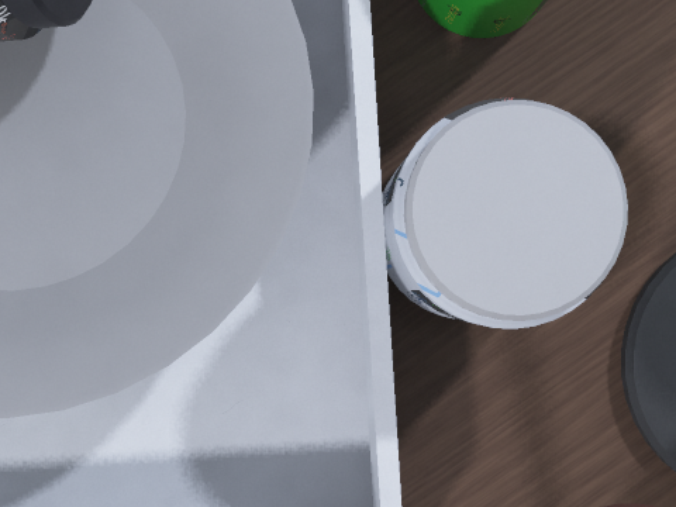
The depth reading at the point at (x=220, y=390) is 23 in.
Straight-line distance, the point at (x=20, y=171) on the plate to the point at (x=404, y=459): 8 in.
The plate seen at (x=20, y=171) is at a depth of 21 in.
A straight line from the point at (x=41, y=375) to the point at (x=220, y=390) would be 4 in long.
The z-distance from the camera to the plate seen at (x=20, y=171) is 21 in.
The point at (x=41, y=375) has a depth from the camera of 20 in.
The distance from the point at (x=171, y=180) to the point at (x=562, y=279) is 7 in.
